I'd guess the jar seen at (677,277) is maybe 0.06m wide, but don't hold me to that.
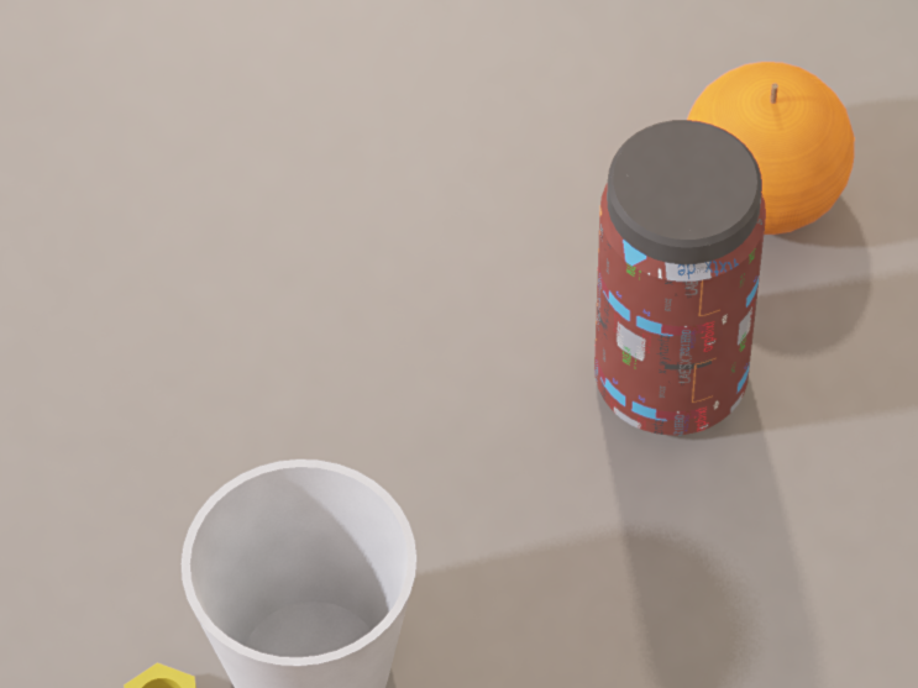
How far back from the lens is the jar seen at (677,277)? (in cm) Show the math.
True size ≈ 5.8 cm
Opposite edges: (598, 274), (757, 280)
Size in pixels = sqrt((757 - 598)^2 + (280 - 274)^2) = 159 px
Focal length ≈ 3450 px
Depth = focal length * true size / size in pixels = 3450 * 5.8 / 159 = 125.8 cm
